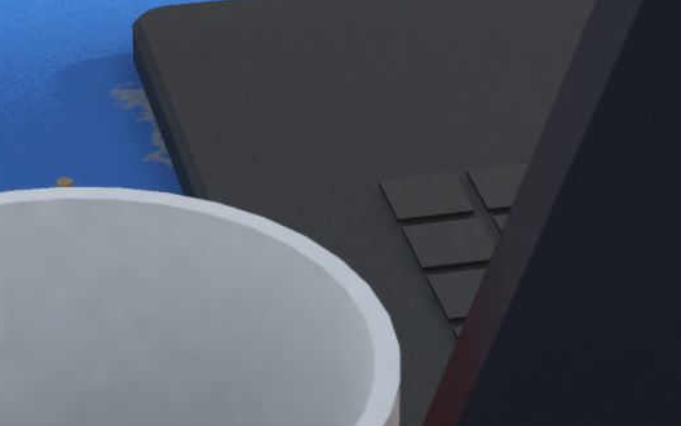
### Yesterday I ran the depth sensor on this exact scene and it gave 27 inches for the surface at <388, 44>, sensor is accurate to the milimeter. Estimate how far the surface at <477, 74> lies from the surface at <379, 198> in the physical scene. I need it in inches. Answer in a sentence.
The segment joining the surface at <379, 198> and the surface at <477, 74> has a length of 2.6 inches.

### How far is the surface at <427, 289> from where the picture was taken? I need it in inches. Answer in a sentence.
In camera coordinates, the surface at <427, 289> has a depth of 23.1 inches.

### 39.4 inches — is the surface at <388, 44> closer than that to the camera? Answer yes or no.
yes

